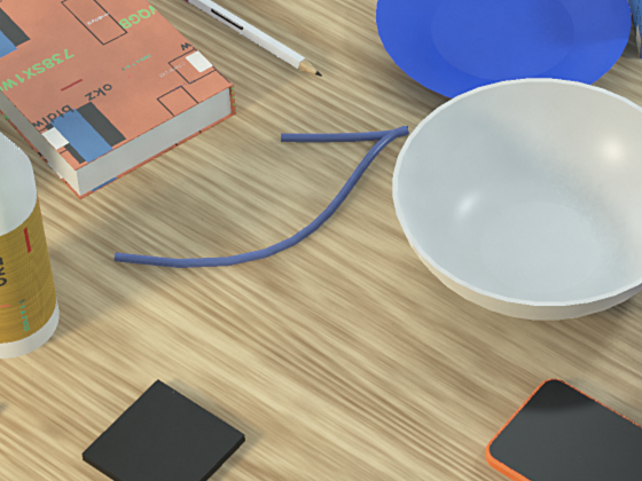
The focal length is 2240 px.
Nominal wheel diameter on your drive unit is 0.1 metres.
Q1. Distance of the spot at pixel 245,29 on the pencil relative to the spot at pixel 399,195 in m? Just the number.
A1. 0.2

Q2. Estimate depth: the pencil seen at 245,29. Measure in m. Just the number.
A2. 1.5

